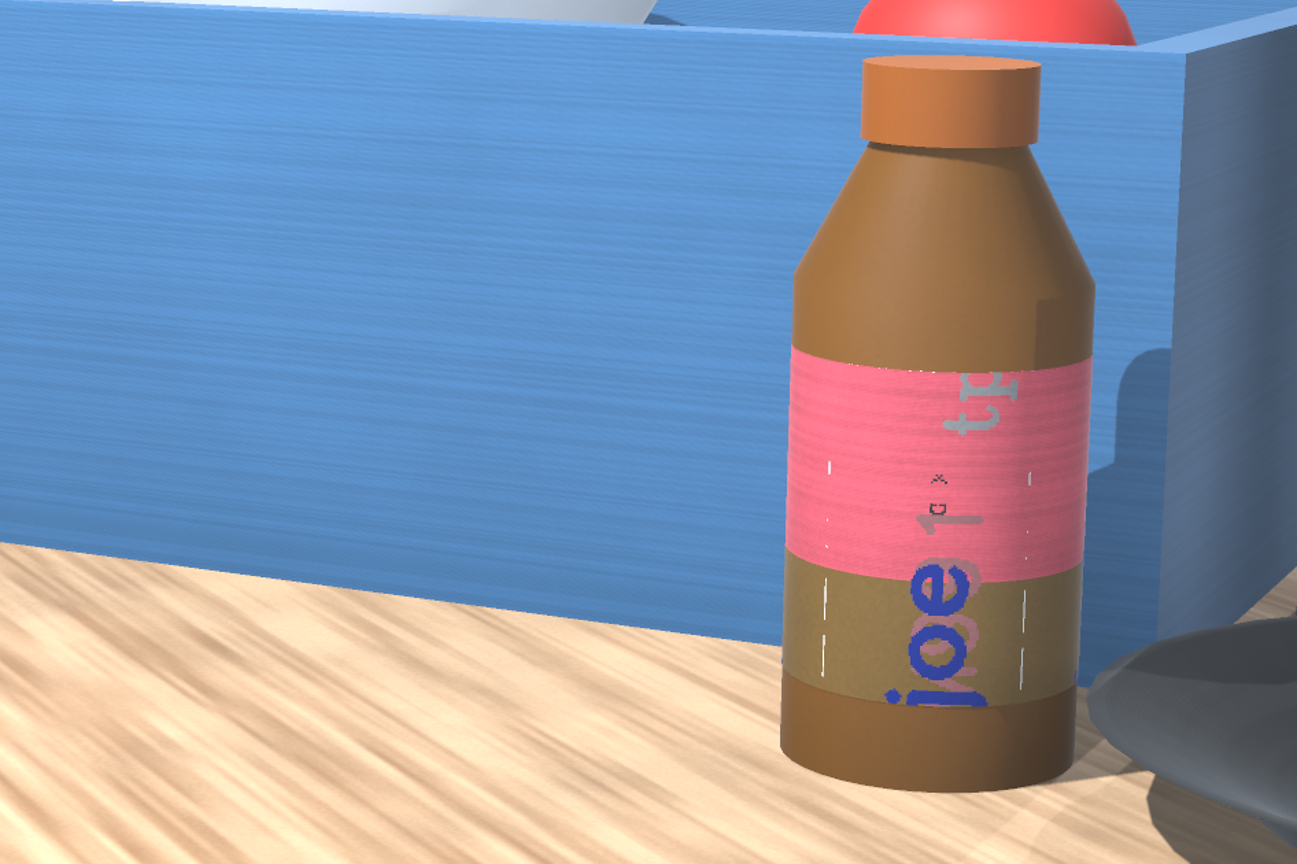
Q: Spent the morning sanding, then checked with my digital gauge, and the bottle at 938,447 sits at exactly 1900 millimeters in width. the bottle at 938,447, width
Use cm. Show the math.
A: 1900 millimeters can't be right, so I'll go by the picture.
Distance ≈ 56.0 cm
Edges: (788, 418), (1088, 429)
Span in pixels = sqrt((1088 - 788)^2 + (429 - 418)^2) = 300 px
Focal length ≈ 3300 px
Physical span = distance * span in pixels / focal length = 56.0 * 300 / 3300 = 5.1 cm
